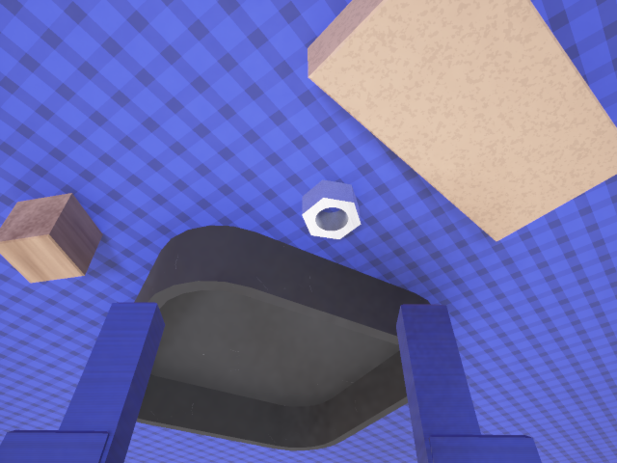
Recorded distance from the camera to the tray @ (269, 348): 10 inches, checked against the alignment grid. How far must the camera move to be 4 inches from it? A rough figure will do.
6 inches.
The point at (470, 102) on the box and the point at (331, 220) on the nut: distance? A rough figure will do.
3 inches.
